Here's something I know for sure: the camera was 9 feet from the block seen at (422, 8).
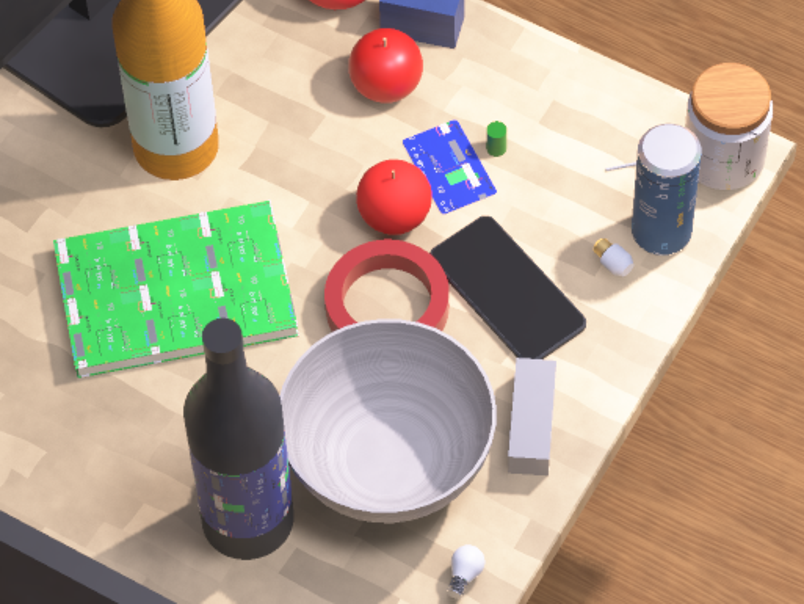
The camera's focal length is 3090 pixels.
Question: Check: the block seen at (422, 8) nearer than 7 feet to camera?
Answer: no

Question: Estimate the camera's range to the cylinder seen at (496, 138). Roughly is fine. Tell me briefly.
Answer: 9 feet.

